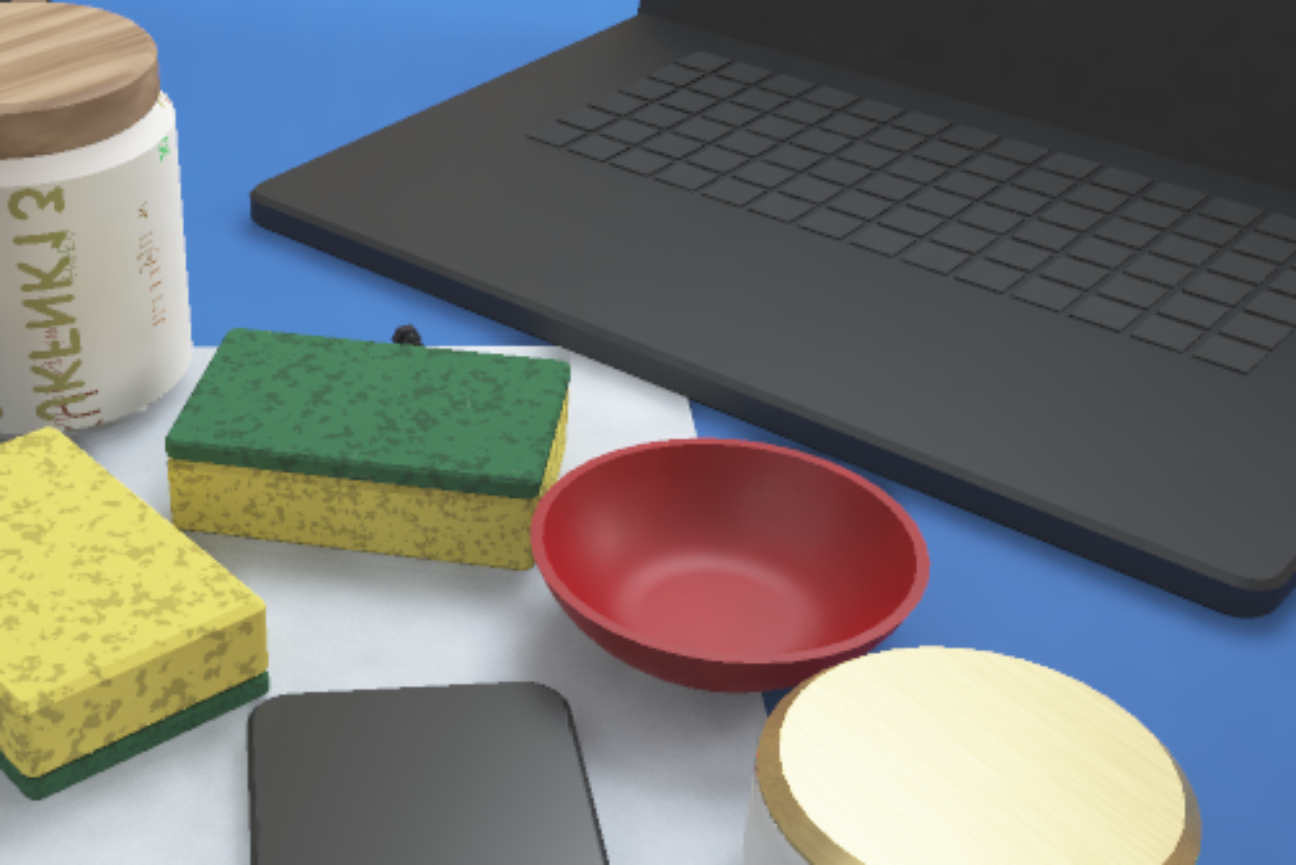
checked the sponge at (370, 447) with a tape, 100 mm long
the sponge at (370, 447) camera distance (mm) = 477
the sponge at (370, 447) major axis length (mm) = 100
